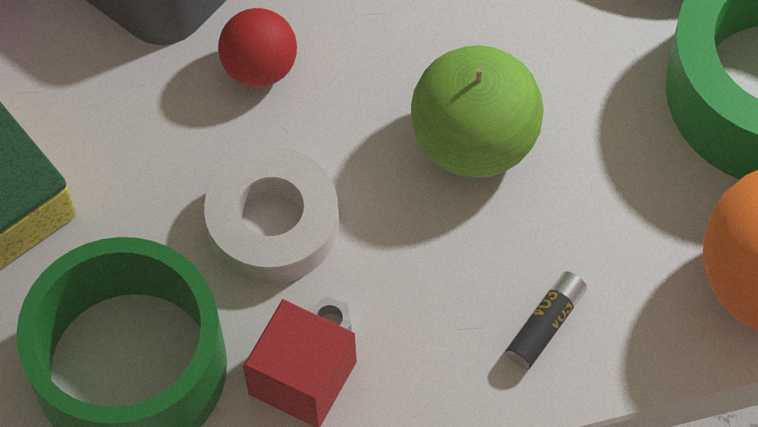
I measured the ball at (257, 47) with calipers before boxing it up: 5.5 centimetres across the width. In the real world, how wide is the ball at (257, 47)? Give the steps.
Physical size ≈ 5.5 cm (given)
So the width is 5.5 cm.
